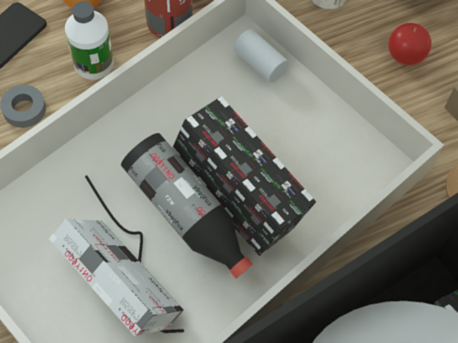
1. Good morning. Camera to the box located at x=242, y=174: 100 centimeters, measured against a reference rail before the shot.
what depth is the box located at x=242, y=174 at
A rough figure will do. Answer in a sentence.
That's given as 100 centimeters.
